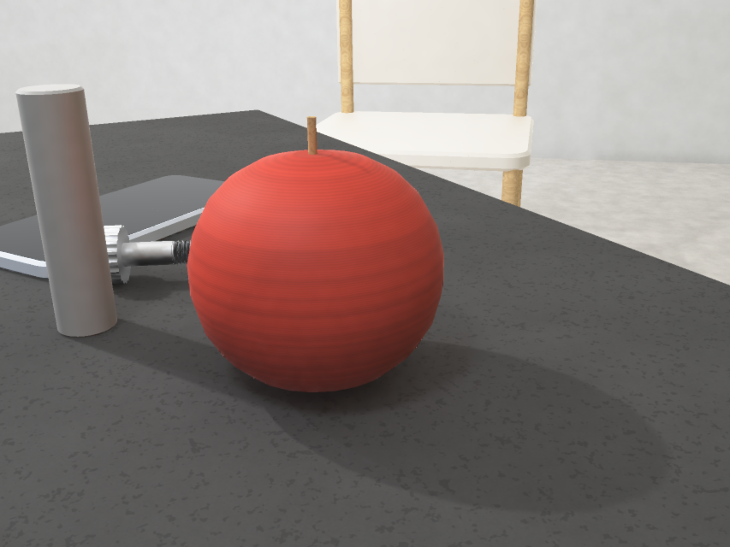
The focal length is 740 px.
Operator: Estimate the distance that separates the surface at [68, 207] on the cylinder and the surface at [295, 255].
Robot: Approximately 99 millimetres.
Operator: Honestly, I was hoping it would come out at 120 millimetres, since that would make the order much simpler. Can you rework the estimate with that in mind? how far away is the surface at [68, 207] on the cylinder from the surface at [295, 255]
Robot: Approximately 99 millimetres.
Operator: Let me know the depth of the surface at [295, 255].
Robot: Approximately 183 millimetres.
